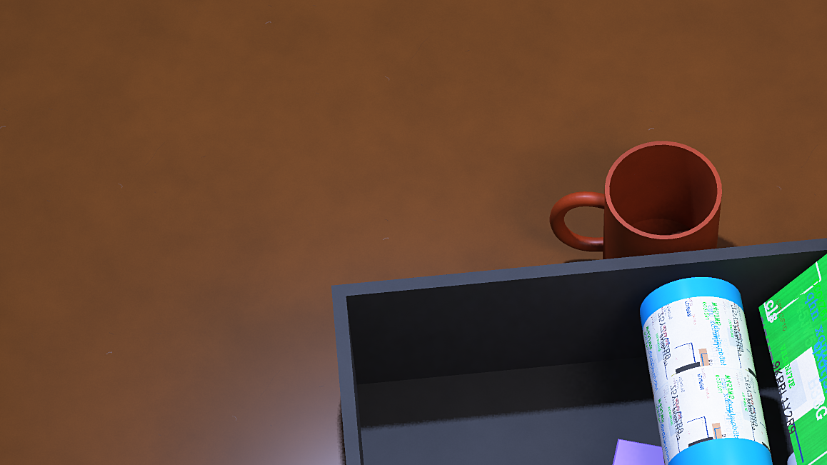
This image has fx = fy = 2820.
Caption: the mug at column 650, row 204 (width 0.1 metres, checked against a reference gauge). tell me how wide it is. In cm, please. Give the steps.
True span ≈ 10.0 cm (as stated)
So the width is 10.0 cm.
